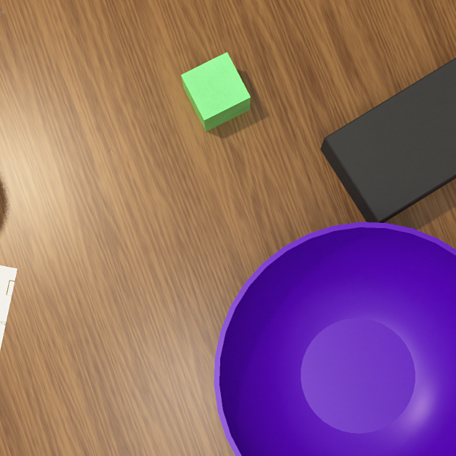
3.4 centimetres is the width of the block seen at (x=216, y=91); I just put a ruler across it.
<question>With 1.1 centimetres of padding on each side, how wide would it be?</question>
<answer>5.6 centimetres</answer>
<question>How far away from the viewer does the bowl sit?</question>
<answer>66.5 centimetres</answer>
